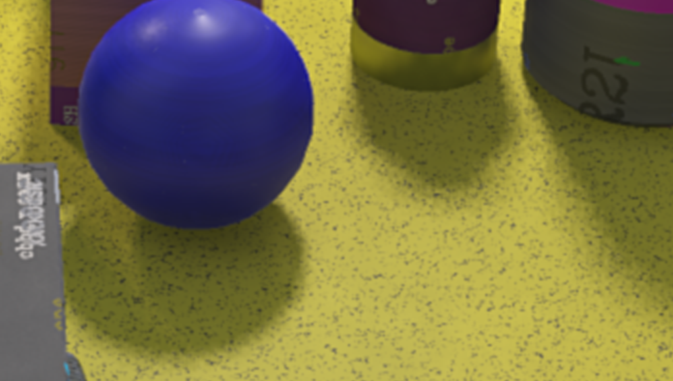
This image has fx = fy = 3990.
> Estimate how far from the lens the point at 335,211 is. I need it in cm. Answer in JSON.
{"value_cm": 125}
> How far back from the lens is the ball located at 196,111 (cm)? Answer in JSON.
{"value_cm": 119}
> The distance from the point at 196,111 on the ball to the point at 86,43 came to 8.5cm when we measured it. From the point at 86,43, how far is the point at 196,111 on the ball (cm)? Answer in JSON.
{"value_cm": 8.5}
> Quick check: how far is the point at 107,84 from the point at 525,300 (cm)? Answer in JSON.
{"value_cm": 14.9}
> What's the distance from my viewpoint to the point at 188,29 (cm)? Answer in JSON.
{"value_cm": 124.3}
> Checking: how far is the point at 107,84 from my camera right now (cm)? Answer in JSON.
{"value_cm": 124.7}
